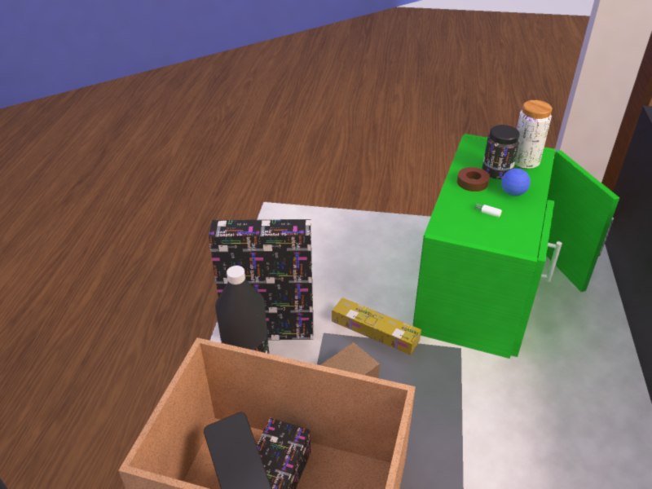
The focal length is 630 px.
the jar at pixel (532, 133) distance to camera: 52.3 inches
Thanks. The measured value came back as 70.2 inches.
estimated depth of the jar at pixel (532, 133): 70.2 inches
